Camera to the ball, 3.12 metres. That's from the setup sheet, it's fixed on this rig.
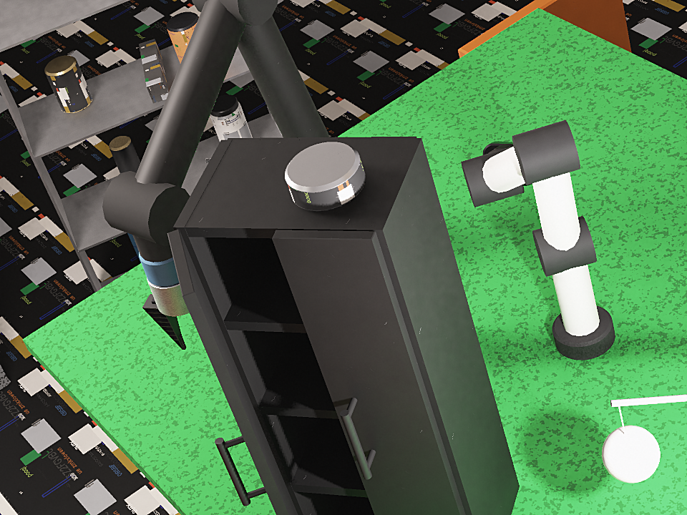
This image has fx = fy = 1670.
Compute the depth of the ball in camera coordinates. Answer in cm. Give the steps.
Distance from the camera ~ 312.0 cm (given)
Answer: 312.0 cm
